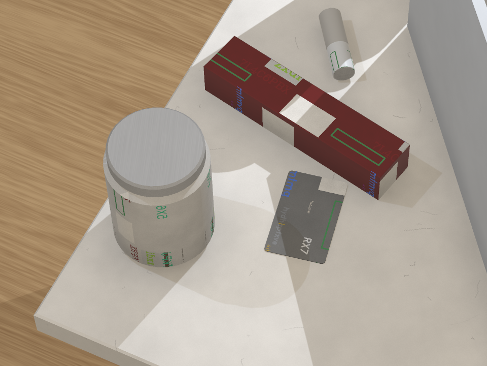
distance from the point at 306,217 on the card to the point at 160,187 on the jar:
0.18 meters.
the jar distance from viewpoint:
1.36 meters.
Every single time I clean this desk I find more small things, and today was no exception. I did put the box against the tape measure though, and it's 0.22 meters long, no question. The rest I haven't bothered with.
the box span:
0.22 meters.
